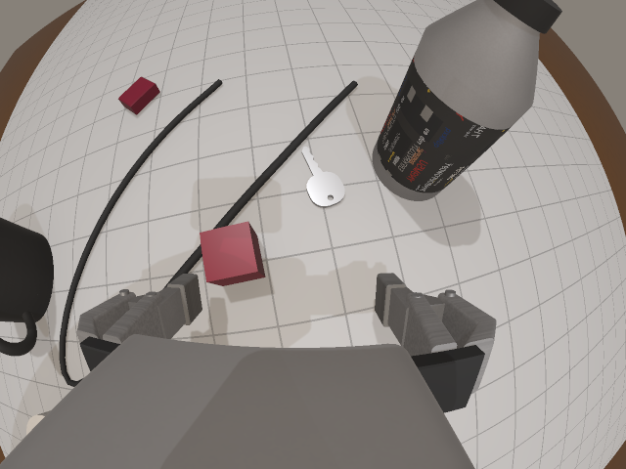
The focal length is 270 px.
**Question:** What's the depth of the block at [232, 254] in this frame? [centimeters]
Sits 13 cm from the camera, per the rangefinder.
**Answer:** It's 13 cm away.

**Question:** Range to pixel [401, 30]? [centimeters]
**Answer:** 23.3 cm.

